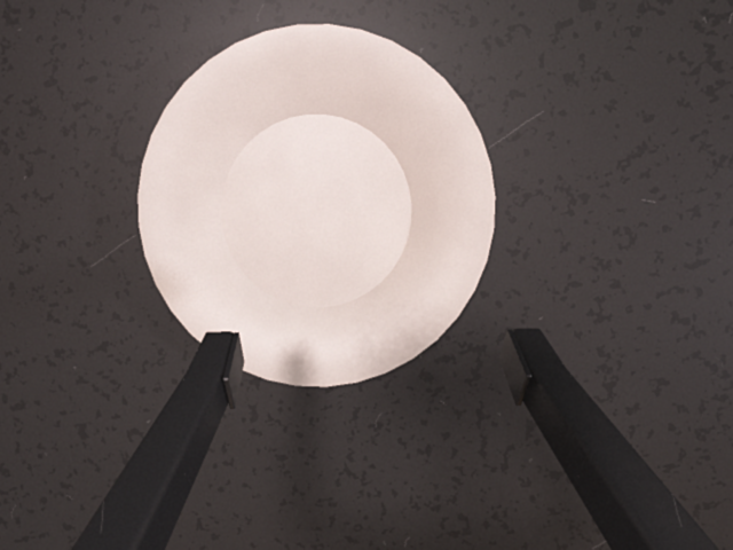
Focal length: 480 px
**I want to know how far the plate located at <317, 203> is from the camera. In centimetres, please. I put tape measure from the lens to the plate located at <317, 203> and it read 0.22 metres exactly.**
22 cm

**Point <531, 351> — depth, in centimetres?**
13.8 cm

